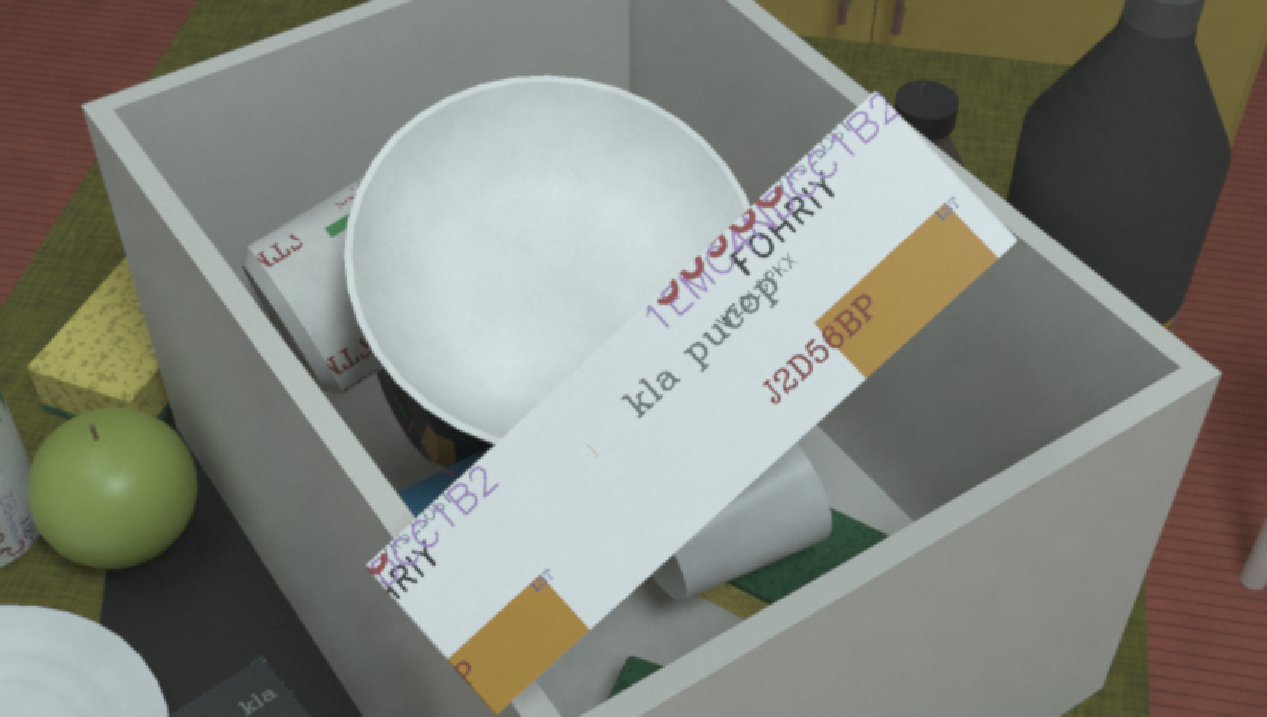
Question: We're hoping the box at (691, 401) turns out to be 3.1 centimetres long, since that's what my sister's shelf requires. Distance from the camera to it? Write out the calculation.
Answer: True size ~ 20.6 cm
Endpoints: (428, 640), (946, 165)
Size in pixels = sqrt((946 - 428)**2 + (640 - 165)**2) = 703 px
Focal length ~ 1660 px
Distance from the camera = focal length * true size / size in pixels = 1660 * 20.6 / 703 = 48.6 cm
